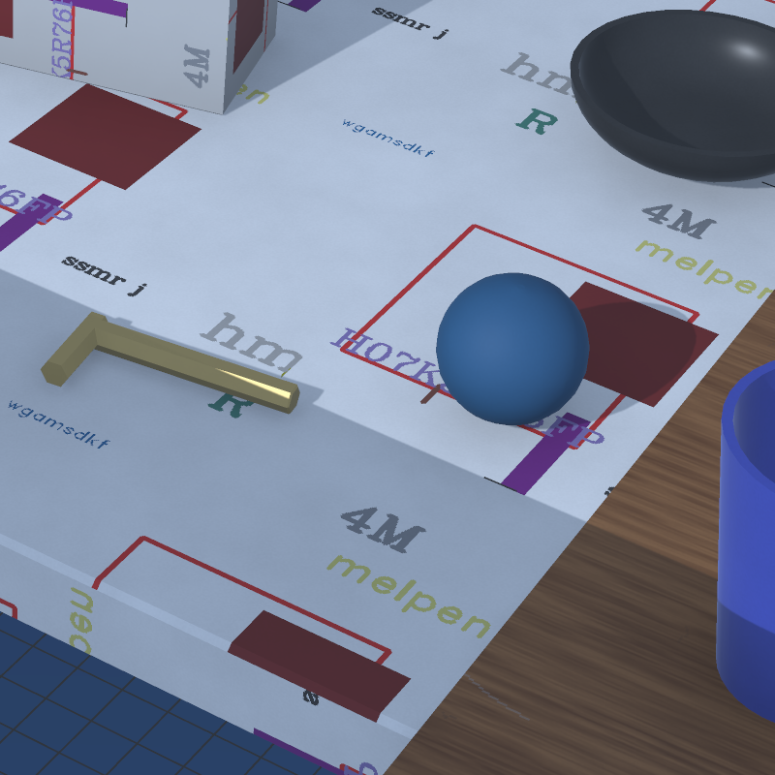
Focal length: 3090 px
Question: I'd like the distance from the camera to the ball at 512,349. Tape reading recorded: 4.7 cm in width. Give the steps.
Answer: True size ~ 4.7 cm (from the question)
Edges: (458, 402), (566, 294)
Size in the image = sqrt((566 - 458)**2 + (402 - 294)**2) = 153 px
Distance = focal length * true size / size in the image = 3090 * 4.7 / 153 = 94.9 cm
